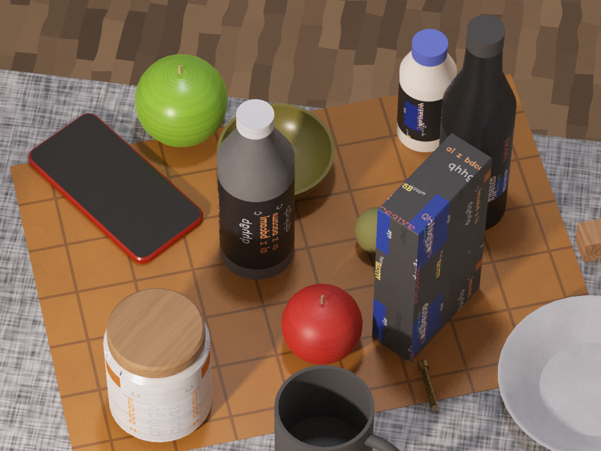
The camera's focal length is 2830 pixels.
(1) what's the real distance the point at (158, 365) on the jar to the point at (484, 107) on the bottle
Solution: Just about 0.34m.
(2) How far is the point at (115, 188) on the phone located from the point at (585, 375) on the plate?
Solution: ~0.43m
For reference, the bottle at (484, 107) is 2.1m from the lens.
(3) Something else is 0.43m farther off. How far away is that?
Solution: It works out to 2.53m.
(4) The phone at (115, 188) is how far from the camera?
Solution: It's 2.23m away.
